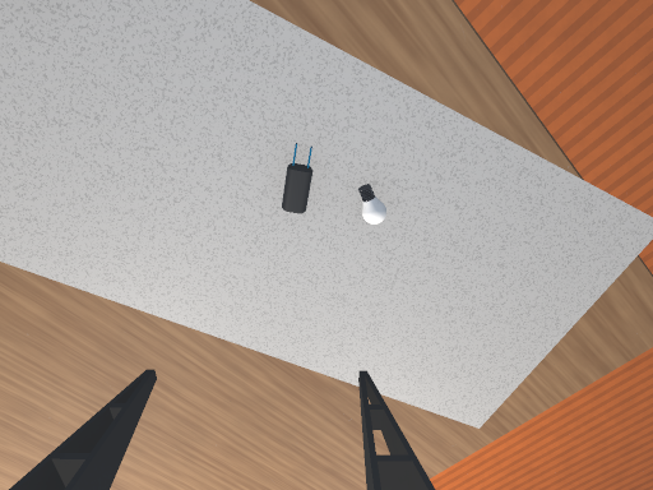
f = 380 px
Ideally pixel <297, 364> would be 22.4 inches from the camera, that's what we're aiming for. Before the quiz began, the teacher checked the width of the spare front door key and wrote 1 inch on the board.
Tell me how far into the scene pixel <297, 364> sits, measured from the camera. 17.1 inches
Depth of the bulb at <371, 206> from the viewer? 13.2 inches
